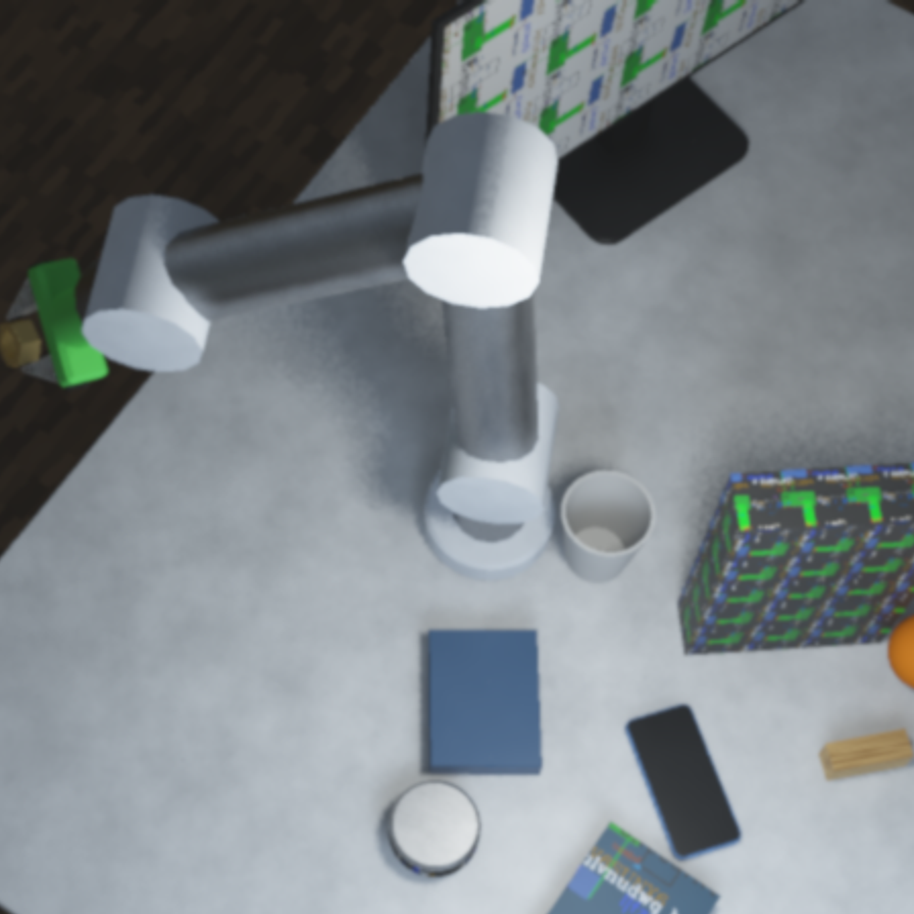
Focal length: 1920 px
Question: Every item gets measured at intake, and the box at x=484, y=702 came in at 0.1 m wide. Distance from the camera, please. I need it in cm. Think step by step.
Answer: Actual size = 10.0 cm, as given
Edges: (429, 701), (539, 701)
Apparent size = 539 - 429 = 110 px
Depth = focal length * actual size / apparent size = 1920 * 10.0 / 110 = 174.5 cm
